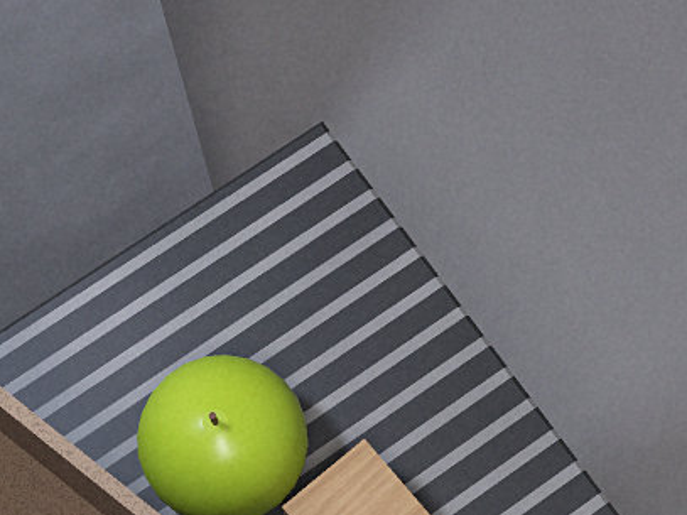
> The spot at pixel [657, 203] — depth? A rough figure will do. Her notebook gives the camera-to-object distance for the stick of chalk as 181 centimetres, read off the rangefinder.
135 centimetres
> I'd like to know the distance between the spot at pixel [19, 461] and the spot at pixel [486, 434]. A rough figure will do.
18 centimetres
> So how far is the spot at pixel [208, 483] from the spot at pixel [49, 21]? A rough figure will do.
36 centimetres
